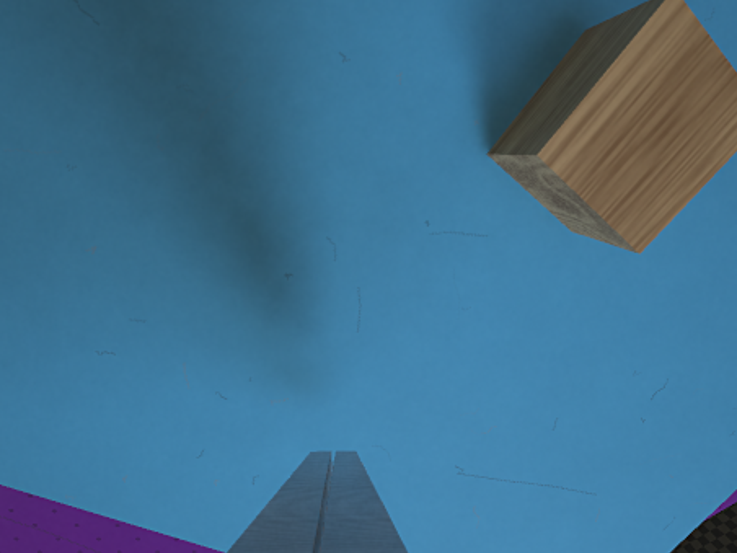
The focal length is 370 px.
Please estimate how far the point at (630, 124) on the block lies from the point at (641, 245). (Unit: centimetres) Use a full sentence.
As the crow flies, the point at (630, 124) on the block to the point at (641, 245) is 2.9 cm.
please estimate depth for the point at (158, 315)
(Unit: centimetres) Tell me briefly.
The depth of the point at (158, 315) is 11.3 cm.
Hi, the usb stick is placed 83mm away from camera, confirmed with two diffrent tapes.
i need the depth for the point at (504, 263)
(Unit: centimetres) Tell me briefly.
The scene depth at the point at (504, 263) is 12 cm.
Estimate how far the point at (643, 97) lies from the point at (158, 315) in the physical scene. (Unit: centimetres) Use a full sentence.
A string stretched from the point at (158, 315) to the point at (643, 97) would measure 13.7 cm.
